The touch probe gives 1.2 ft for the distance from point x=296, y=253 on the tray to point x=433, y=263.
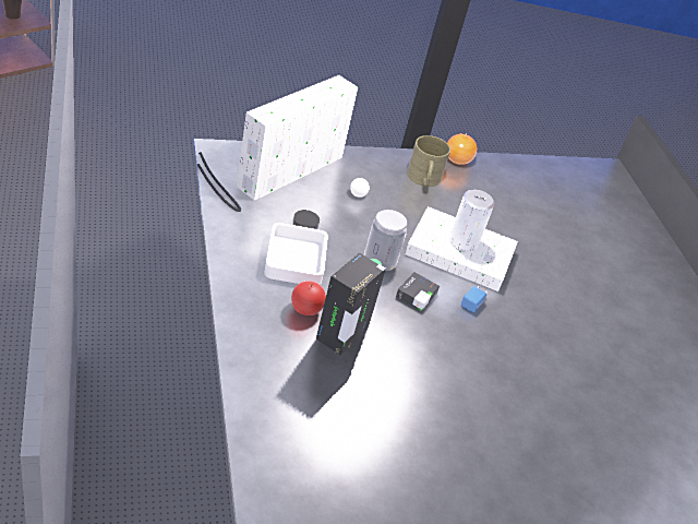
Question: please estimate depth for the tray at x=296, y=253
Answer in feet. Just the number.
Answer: 7.5

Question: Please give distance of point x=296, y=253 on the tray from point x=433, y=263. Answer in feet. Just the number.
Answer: 1.2

